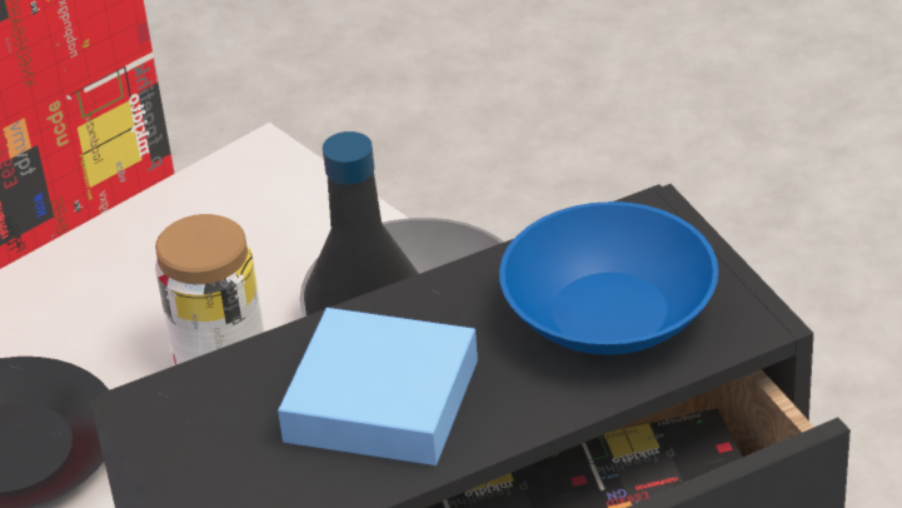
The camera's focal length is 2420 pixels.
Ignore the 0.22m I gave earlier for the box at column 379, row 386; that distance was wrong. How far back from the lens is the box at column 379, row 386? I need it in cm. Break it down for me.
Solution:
True size ~ 9.0 cm
Edge pixels: (295, 372), (462, 398)
Apparent size = sqrt((462 - 295)**2 + (398 - 372)**2) = 169 px
Depth = focal length * true size / apparent size = 2420 * 9.0 / 169 = 128.9 cm
